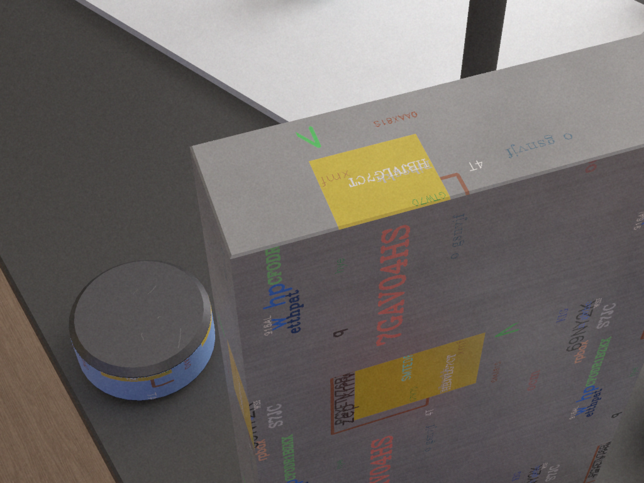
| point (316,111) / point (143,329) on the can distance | 23.3cm |
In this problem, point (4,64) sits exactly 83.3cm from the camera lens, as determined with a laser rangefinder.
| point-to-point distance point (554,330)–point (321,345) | 10.9cm |
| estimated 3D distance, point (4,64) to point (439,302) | 54.1cm |
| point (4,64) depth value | 83.3cm |
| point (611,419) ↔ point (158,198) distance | 35cm |
